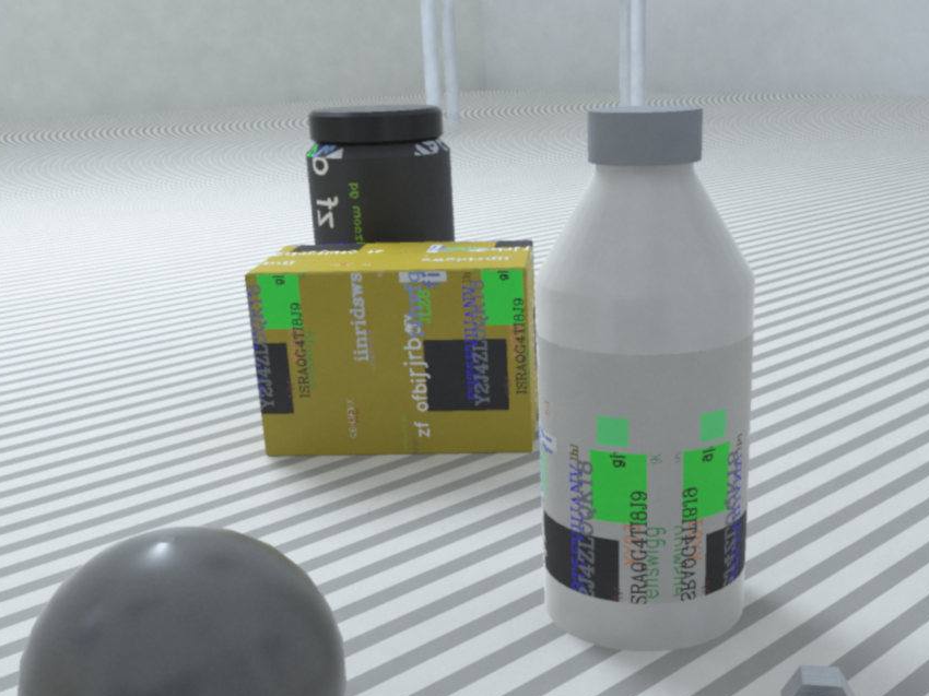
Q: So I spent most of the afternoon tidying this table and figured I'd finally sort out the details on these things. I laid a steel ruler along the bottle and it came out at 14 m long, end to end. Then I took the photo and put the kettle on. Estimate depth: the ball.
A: About 20.5 centimeters.
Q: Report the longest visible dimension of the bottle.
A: About 14.5 centimeters, going by the photo. Is 14 m a typo?
